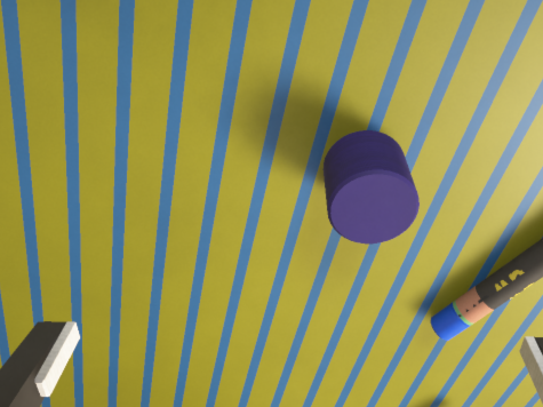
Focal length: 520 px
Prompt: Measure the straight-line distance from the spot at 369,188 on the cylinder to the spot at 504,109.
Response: Roughly 5.7 centimeters.

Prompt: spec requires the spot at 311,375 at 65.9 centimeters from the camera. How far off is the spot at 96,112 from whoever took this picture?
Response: Roughly 17.9 centimeters.

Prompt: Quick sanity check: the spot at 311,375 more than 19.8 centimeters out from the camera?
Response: Yes.

